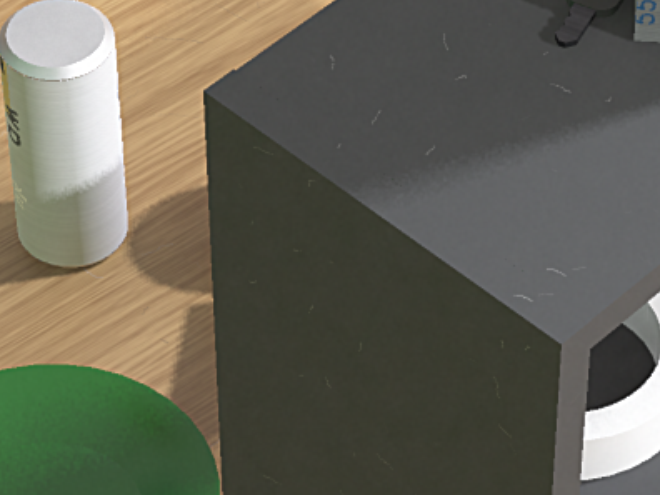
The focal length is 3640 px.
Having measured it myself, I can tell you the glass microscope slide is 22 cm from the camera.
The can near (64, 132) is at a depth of 168 cm.
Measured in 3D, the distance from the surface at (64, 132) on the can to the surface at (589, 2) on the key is 47 cm.
